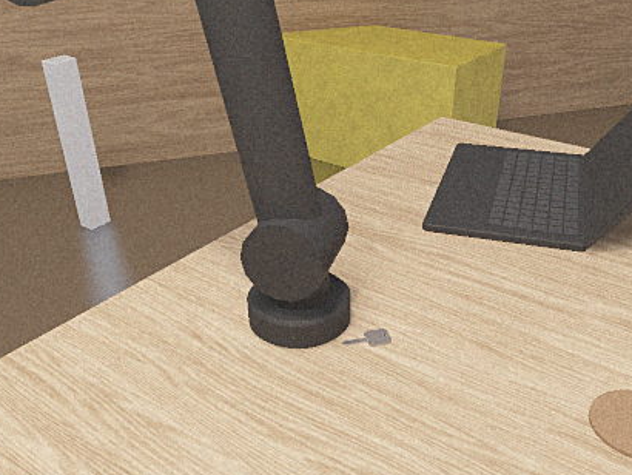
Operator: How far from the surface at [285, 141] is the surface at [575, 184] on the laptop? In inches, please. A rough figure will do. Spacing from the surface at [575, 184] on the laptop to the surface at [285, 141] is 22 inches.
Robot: I get 22 inches.
